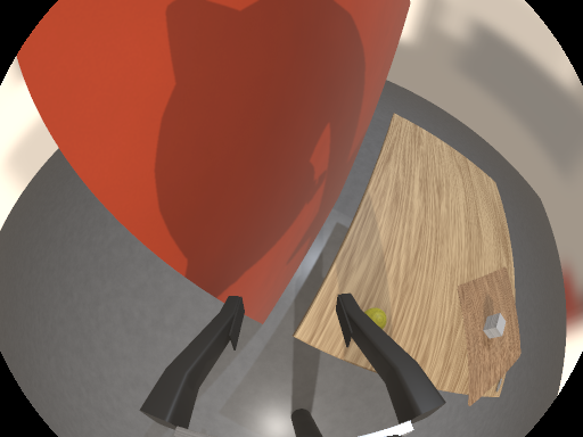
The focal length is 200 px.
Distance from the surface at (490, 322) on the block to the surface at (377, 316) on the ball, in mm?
Around 337 millimetres
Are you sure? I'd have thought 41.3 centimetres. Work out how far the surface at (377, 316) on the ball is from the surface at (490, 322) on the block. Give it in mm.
Around 337 millimetres
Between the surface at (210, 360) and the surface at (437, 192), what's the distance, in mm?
Around 591 millimetres
